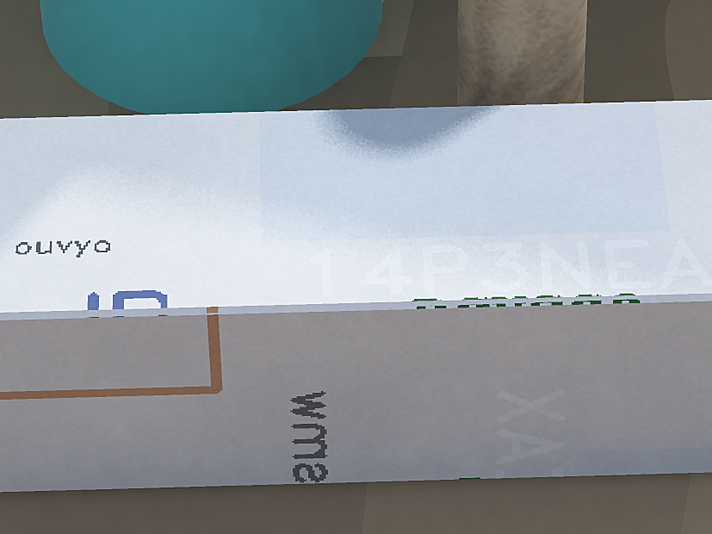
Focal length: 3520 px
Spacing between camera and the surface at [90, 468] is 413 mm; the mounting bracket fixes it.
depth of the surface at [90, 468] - 413 mm
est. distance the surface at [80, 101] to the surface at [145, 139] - 52 mm
